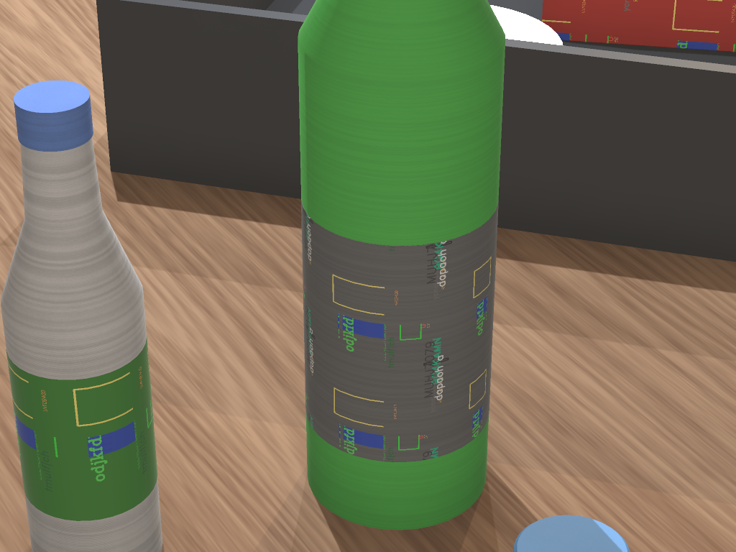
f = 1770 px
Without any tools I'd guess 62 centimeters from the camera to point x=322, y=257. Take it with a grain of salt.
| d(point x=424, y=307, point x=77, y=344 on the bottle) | 15.1 centimeters |
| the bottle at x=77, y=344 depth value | 72.7 centimeters |
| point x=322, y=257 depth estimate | 77.3 centimeters |
